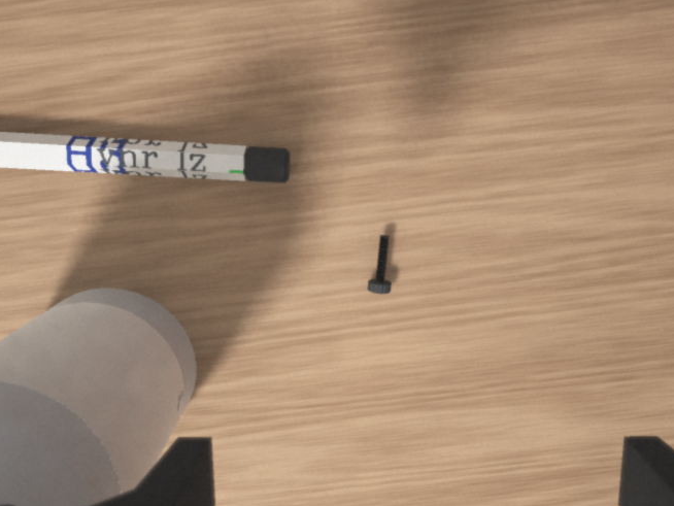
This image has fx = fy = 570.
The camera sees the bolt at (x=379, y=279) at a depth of 17.5 cm.
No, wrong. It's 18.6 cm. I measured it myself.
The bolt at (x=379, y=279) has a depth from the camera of 18.6 cm.
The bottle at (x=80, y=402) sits 13.1 cm from the camera.
